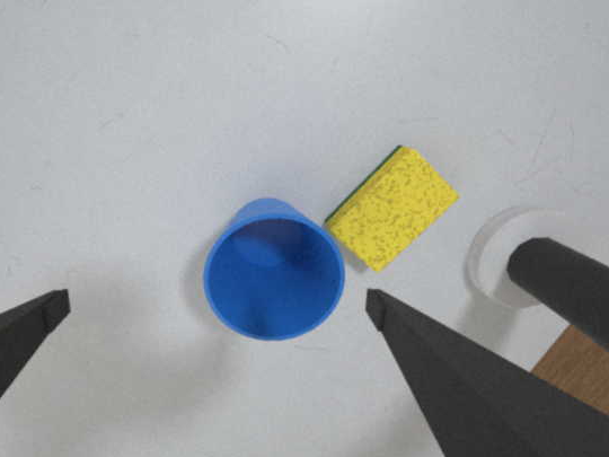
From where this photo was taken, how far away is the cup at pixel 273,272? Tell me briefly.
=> Estimated at 31.1 cm.
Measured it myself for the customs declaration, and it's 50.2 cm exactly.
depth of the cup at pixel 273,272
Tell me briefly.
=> Depth: 50.2 cm.
